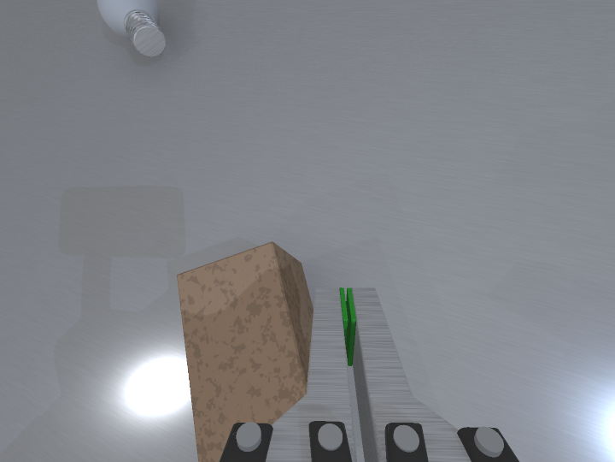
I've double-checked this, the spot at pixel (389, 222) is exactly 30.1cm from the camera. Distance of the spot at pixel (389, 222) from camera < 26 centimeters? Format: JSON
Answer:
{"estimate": false}
